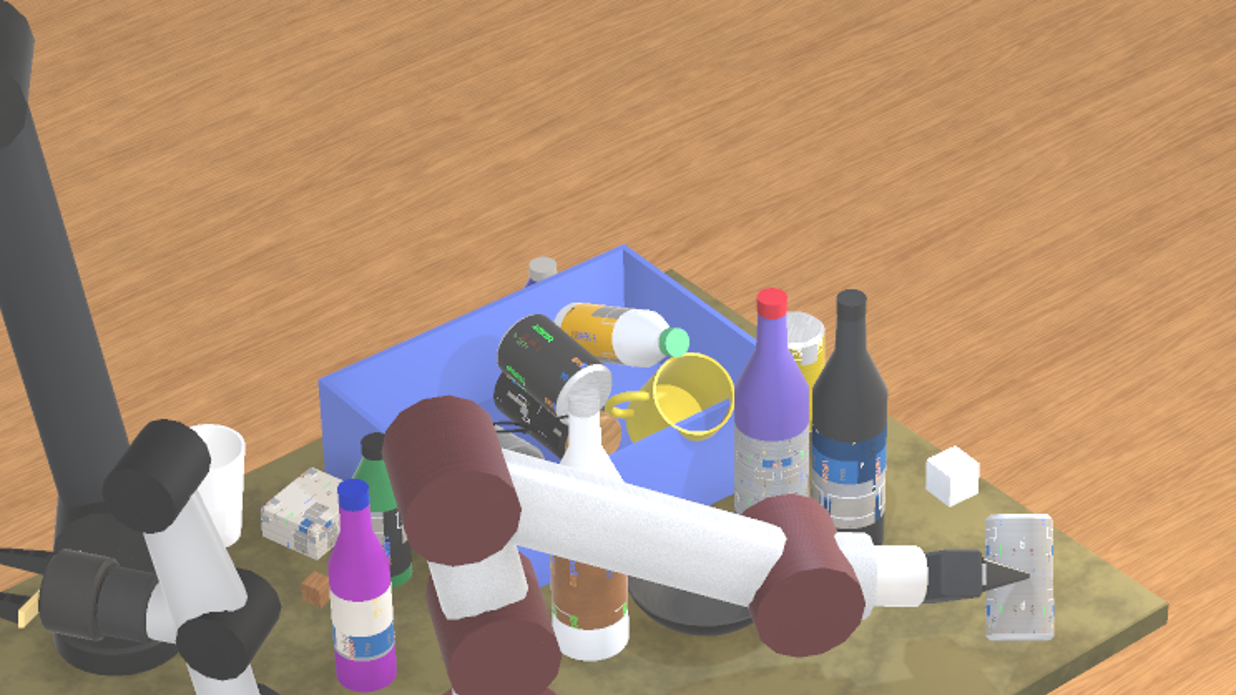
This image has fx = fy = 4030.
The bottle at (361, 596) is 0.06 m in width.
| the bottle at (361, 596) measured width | 0.06 m |
